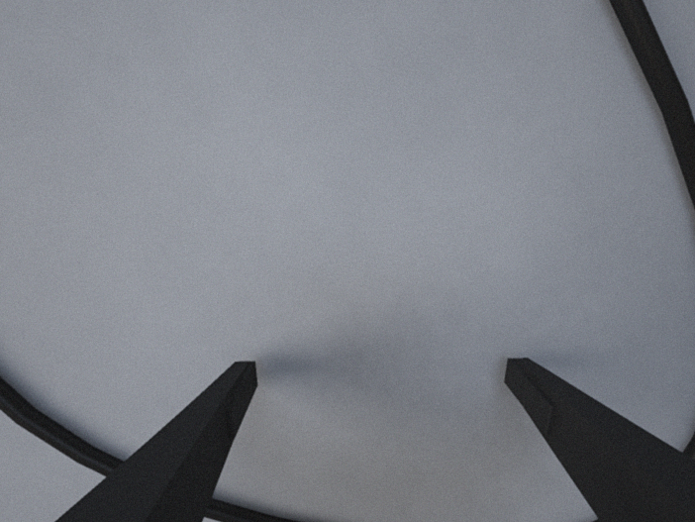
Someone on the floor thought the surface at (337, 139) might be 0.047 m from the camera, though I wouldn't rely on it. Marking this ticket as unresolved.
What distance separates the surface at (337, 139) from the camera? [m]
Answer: approximately 0.099 m
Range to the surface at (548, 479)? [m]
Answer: approximately 0.125 m
